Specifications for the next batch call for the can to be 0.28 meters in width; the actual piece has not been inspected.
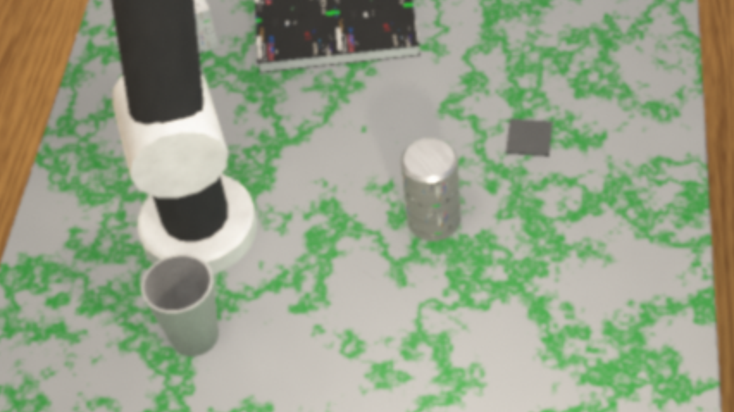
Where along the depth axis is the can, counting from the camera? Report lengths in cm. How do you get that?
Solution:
True size: about 6.6 cm
Endpoints: (403, 191), (459, 187)
Size in pixels = sqrt((459 - 403)^2 + (191 - 187)^2) = 56 px
Focal length: about 1400 px
Depth = focal length * true size / size in pixels = 1400 * 6.6 / 56 = 165.0 cm
